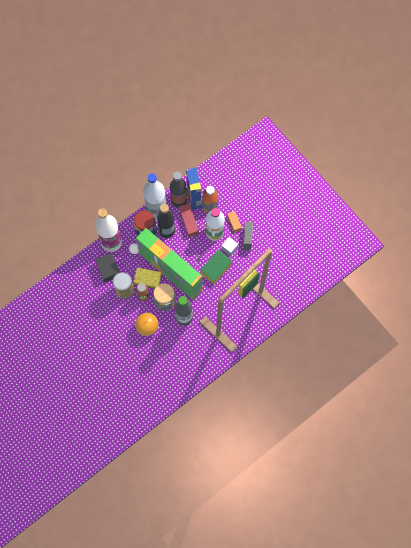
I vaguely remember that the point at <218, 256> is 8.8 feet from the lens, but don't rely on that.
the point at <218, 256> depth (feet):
10.5
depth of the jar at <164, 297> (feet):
10.1
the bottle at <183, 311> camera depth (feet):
9.8
